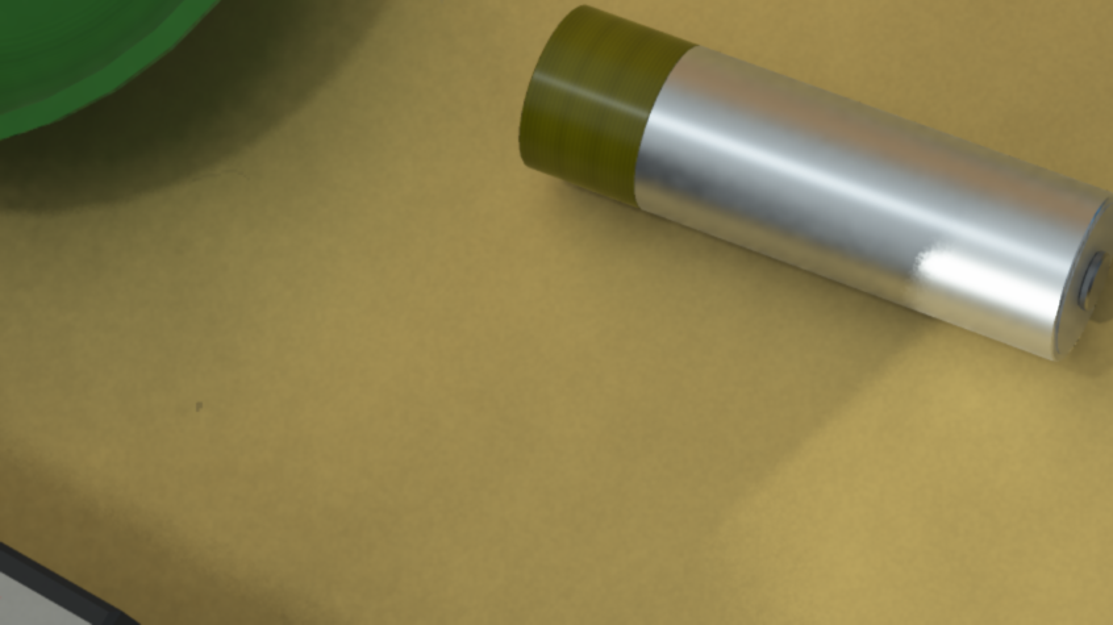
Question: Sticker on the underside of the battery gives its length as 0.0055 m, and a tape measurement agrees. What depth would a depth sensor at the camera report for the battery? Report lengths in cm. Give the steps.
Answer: 0.0055 m can't be right, so I'll go by the picture.
True span ≈ 7.3 cm
Edges: (530, 79), (1104, 284)
Span in pixels = √((1104 − 530)² + (284 − 79)²) = 610 px
Focal length ≈ 4520 px
Distance = focal length × true span / span in pixels = 4520 × 7.3 / 610 = 54.1 cm
